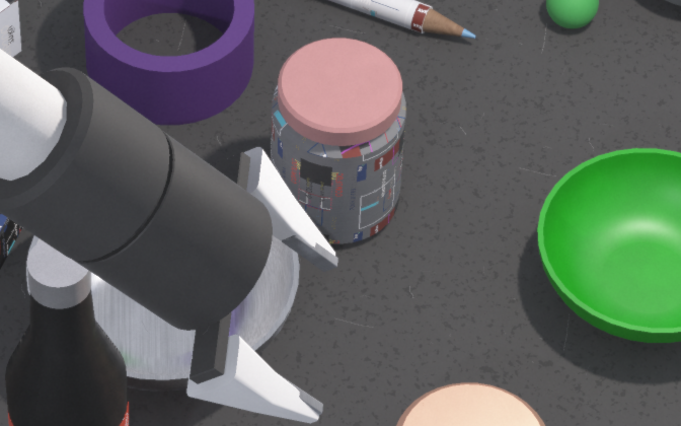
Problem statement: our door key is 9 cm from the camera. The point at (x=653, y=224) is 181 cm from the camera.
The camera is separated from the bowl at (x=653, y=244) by 180 cm.
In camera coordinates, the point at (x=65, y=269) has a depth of 150 cm.
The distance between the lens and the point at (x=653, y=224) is 181 cm.
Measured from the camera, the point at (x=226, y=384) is 126 cm away.
